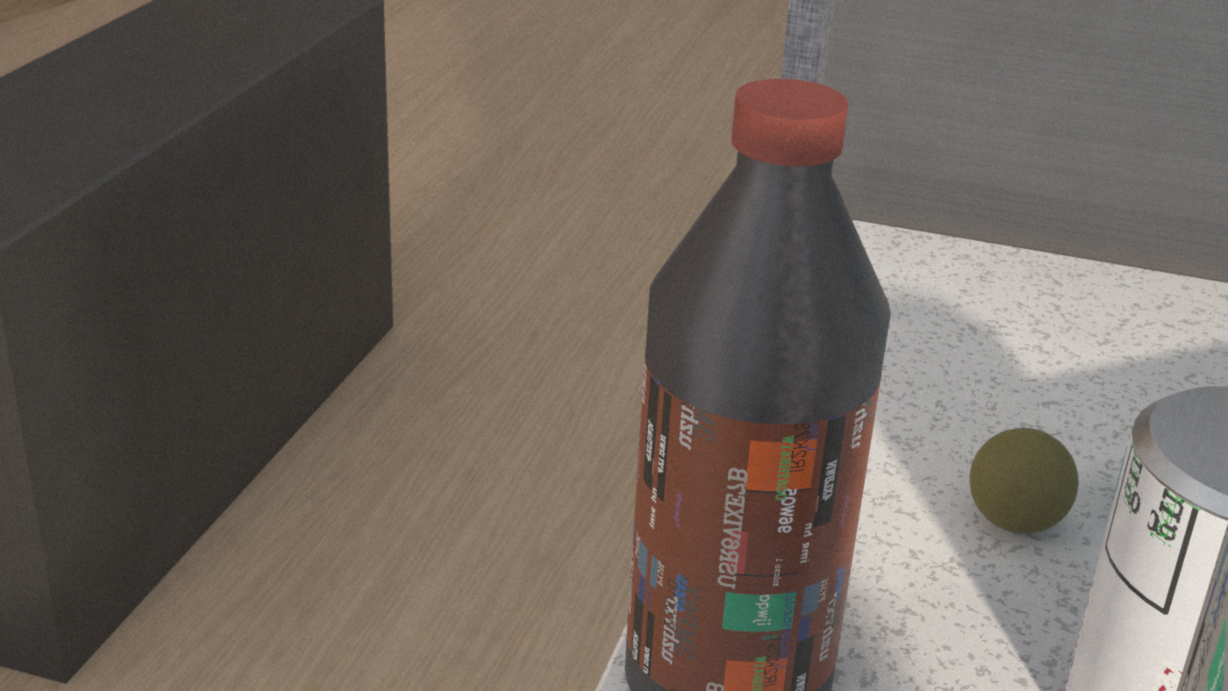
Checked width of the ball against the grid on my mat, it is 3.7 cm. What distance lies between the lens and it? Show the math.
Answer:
Actual size ≈ 3.7 cm (from the question)
Opposite edges: (969, 480), (1078, 480)
Apparent size = 1078 - 969 = 109 px
Focal length ≈ 1530 px
Depth = focal length × actual size / apparent size = 1530 × 3.7 / 109 = 51.9 cm
